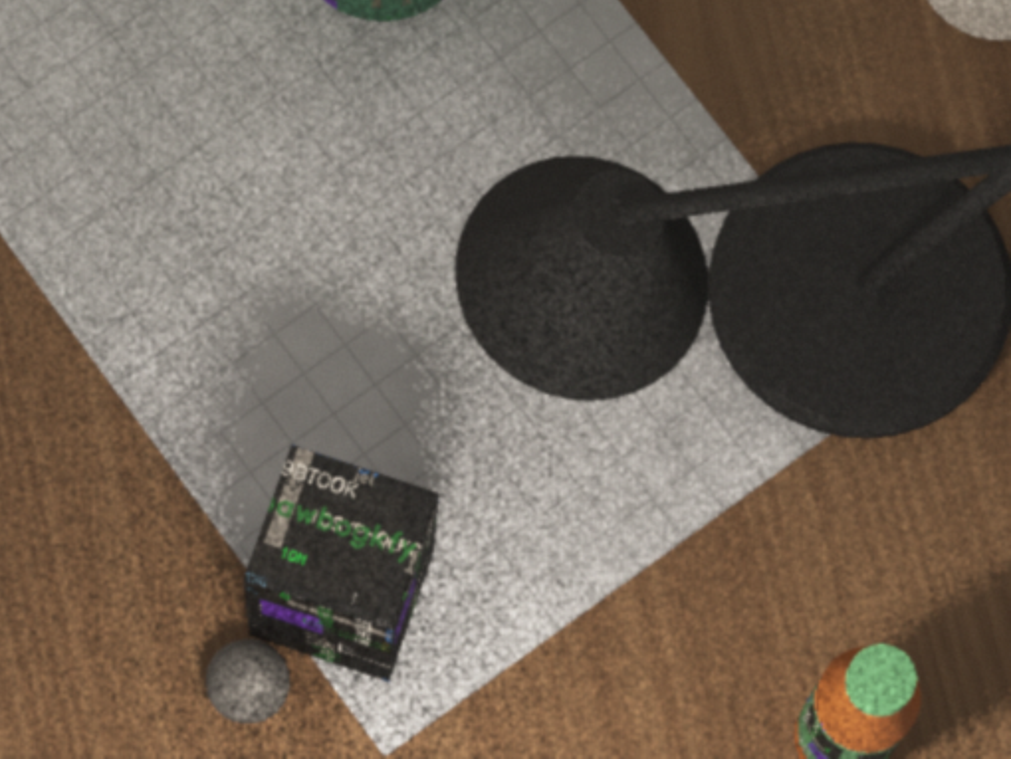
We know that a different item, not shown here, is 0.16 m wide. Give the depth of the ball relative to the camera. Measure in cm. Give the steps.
Actual size ≈ 3.8 cm
Endpoints: (207, 681), (288, 681)
Size in pixels = 288 - 207 = 81 px
Focal length ≈ 3980 px
Depth = focal length × actual size / size in pixels = 3980 × 3.8 / 81 = 186.7 cm
